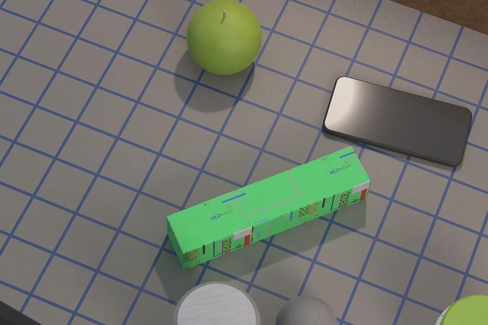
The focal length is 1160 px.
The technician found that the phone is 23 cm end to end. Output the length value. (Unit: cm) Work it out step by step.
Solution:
Physical size ~ 23.0 cm (from the question)
No estimate is needed, so the answer is 23.0 cm.
